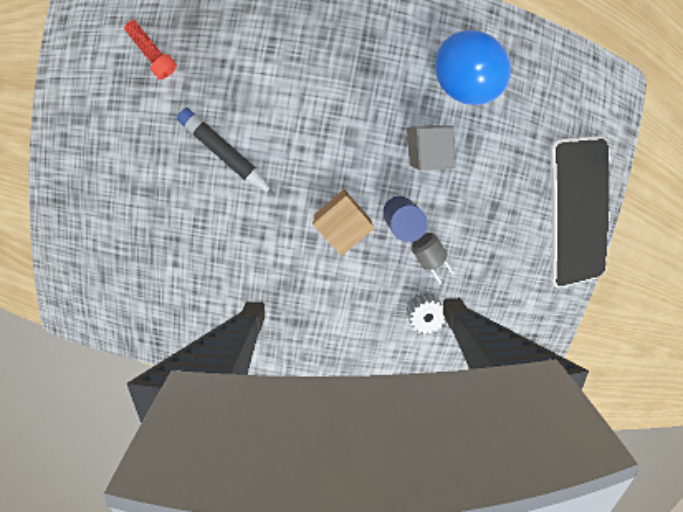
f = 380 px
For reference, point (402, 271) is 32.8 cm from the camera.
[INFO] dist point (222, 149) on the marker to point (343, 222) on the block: 10.8 cm
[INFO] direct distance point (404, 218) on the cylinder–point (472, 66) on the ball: 11.8 cm
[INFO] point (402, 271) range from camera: 32.8 cm
